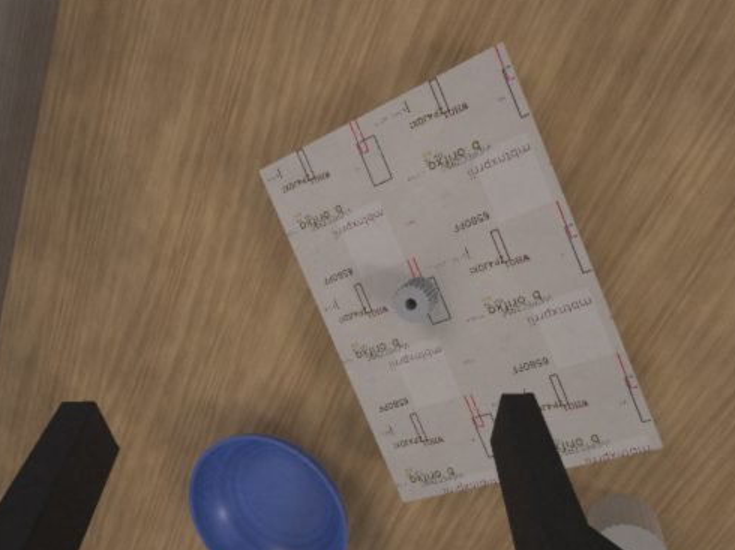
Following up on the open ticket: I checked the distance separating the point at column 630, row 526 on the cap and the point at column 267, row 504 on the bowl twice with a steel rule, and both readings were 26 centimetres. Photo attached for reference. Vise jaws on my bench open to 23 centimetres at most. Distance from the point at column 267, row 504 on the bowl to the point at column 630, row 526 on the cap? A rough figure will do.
26 centimetres
